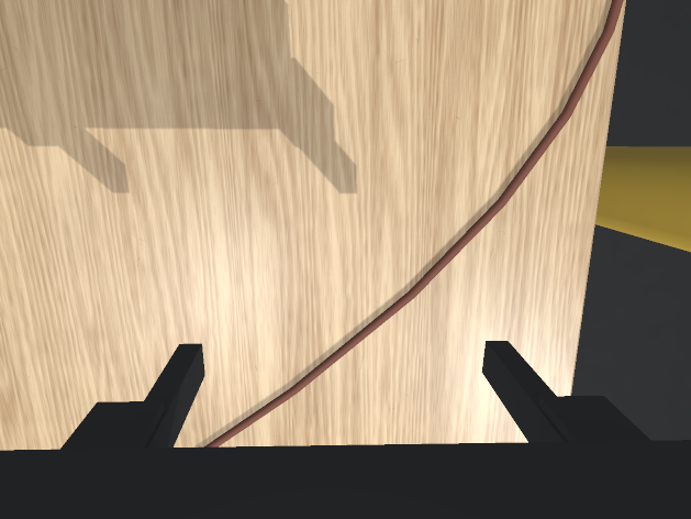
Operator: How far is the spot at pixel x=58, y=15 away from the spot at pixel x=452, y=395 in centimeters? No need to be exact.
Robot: 29 cm
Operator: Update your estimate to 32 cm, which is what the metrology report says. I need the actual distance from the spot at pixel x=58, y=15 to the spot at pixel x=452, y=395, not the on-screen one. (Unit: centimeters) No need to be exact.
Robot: 32 cm
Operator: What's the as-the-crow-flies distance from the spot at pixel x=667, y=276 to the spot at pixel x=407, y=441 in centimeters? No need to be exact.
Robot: 144 cm
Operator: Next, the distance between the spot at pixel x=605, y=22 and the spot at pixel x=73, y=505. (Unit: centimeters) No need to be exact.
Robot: 30 cm
